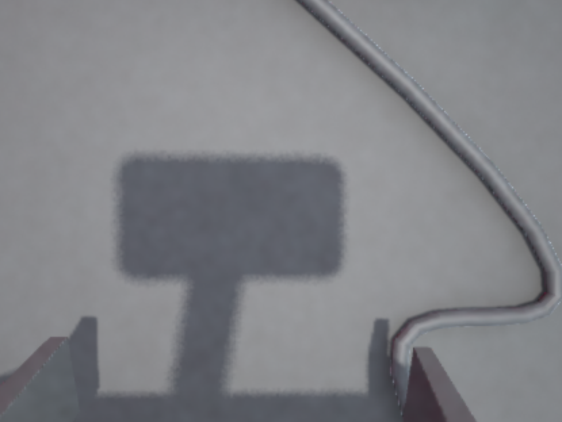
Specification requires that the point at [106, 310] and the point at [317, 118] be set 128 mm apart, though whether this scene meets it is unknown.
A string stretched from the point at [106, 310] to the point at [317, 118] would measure 84 mm.
